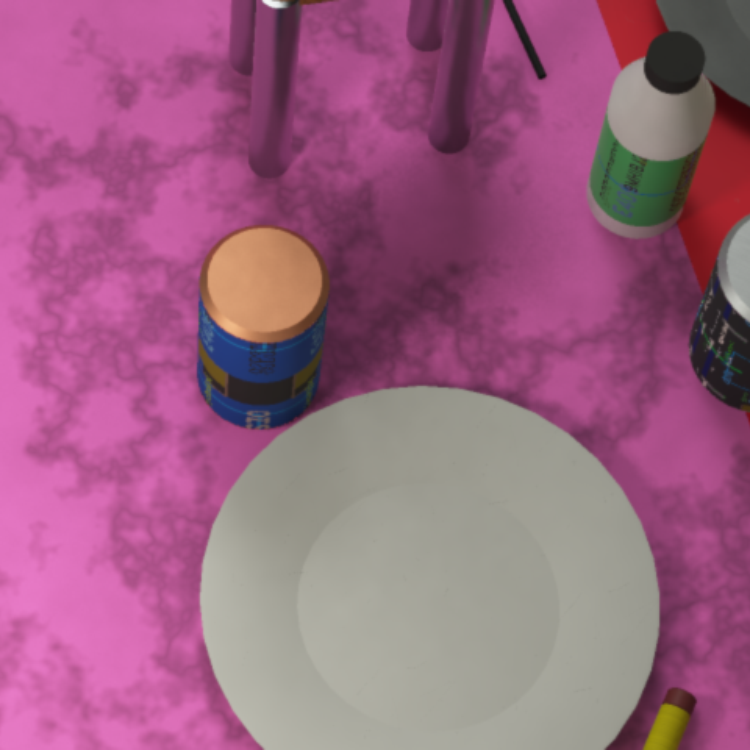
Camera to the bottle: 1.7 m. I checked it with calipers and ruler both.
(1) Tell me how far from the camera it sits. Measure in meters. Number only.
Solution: 1.7
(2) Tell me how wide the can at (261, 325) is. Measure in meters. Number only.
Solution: 0.06
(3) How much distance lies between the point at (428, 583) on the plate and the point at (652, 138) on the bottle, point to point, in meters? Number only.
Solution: 0.26
